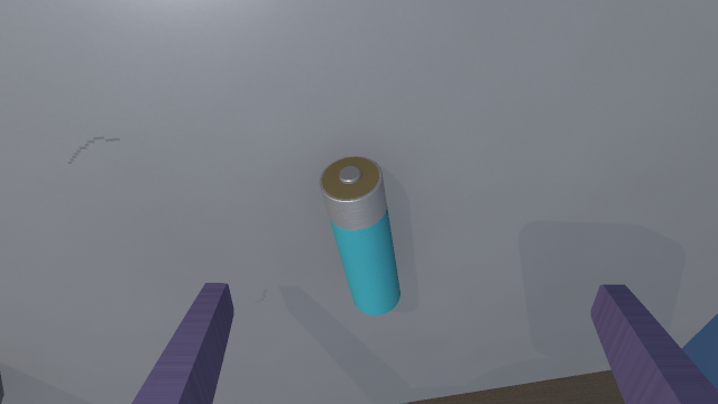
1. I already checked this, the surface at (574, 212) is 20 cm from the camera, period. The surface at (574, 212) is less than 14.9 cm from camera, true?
no
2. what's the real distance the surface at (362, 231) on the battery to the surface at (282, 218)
around 3.4 cm
